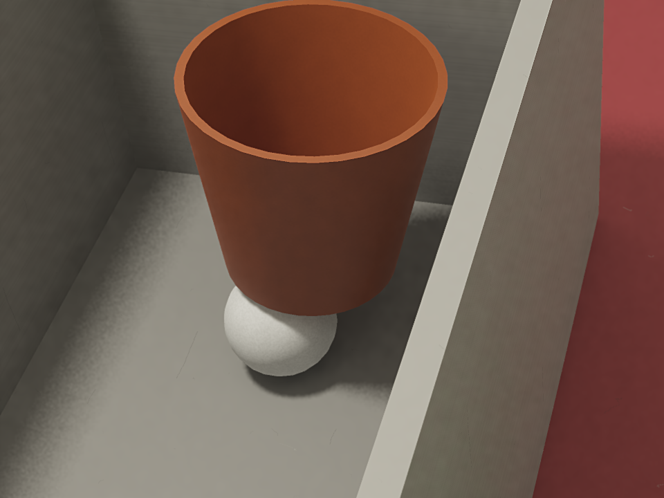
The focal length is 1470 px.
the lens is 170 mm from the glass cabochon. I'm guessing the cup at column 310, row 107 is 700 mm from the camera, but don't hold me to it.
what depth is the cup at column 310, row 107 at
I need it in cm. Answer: 51.2 centimetres
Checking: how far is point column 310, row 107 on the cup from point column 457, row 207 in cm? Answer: 18.3 centimetres
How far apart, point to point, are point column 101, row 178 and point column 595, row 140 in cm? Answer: 19.5 centimetres
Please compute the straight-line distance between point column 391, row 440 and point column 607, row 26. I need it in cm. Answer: 40.7 centimetres
